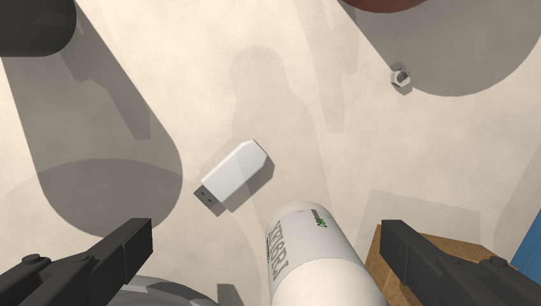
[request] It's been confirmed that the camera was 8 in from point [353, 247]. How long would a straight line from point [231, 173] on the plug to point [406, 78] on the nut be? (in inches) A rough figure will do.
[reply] 5 in
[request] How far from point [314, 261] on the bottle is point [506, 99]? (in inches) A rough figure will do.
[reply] 6 in
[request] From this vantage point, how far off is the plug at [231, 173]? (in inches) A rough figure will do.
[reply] 7 in
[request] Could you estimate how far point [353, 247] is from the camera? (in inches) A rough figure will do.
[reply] 8 in
